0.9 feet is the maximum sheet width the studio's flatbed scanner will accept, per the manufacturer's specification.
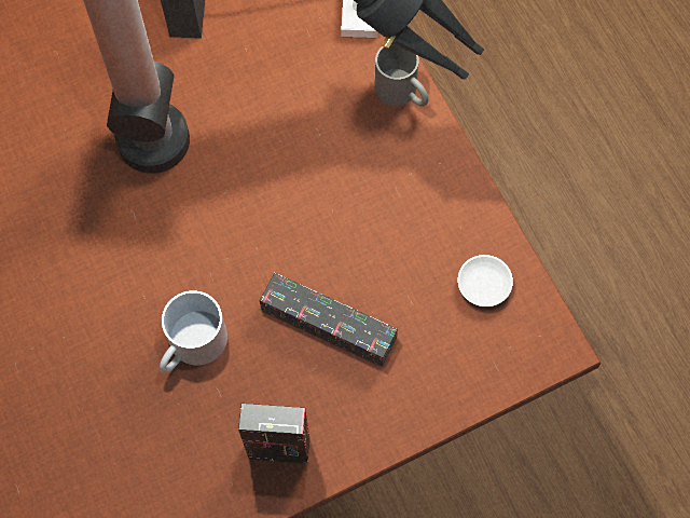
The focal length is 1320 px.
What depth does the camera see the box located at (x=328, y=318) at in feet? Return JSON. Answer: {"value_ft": 6.2}
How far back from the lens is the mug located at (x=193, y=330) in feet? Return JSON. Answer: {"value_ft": 6.4}
